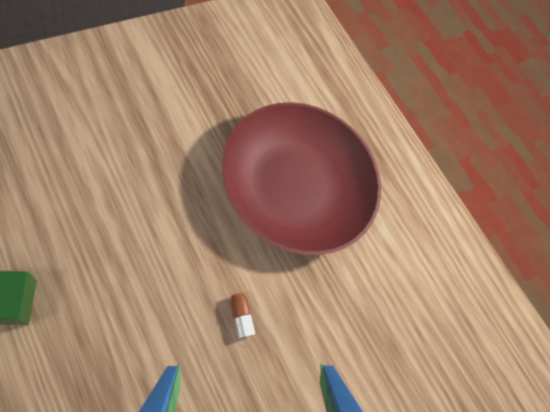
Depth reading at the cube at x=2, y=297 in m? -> Approx. 0.298 meters.
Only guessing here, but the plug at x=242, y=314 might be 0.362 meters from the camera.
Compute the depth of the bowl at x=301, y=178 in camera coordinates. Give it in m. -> Approx. 0.427 meters.
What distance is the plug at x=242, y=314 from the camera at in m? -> Approx. 0.357 meters.
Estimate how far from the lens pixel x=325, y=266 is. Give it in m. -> Approx. 0.406 meters.
